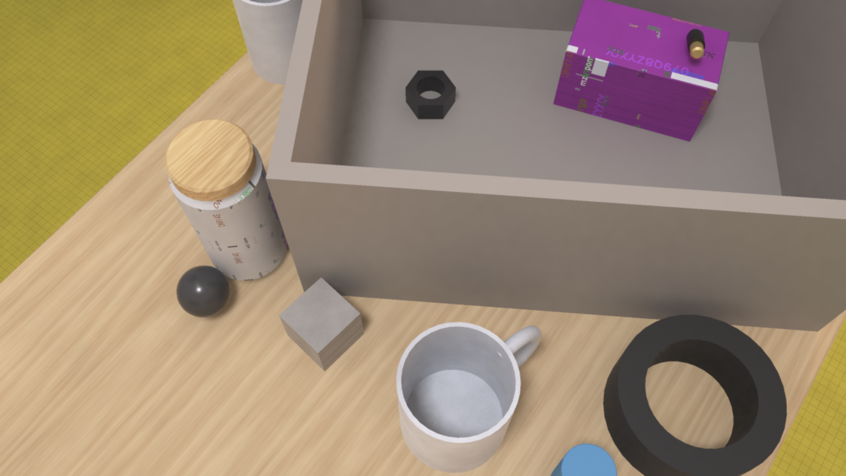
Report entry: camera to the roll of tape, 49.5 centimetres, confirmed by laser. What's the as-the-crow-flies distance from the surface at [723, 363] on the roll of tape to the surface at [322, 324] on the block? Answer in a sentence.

It comes to 25.8 centimetres.

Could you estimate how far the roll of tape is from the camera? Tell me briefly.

49.5 centimetres from the camera.

